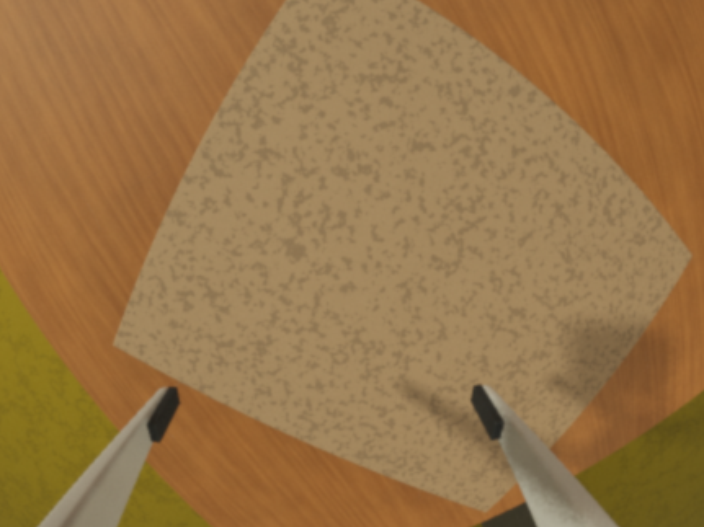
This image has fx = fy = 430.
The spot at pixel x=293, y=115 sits 16 centimetres from the camera.
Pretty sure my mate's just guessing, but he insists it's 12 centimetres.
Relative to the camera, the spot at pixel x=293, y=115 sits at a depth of 16 centimetres.
